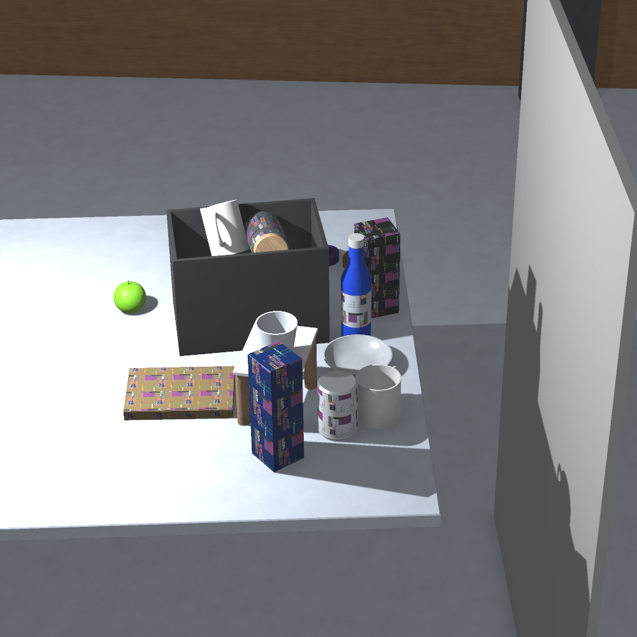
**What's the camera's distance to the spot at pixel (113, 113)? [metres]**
6.14

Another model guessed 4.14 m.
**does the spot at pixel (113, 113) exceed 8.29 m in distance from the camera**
No

